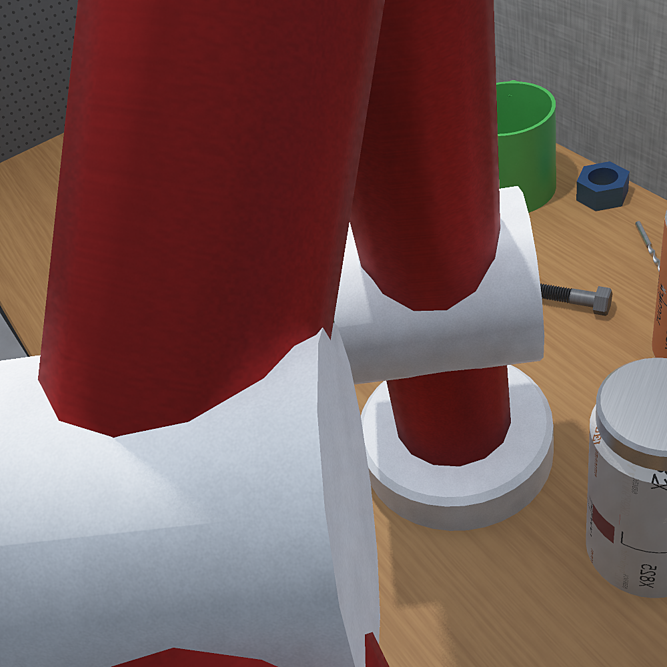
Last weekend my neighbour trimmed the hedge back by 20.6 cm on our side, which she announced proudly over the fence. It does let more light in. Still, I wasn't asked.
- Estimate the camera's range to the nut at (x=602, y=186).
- About 72 cm.
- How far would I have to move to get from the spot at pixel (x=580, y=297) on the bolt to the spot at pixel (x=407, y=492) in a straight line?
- About 22 cm.
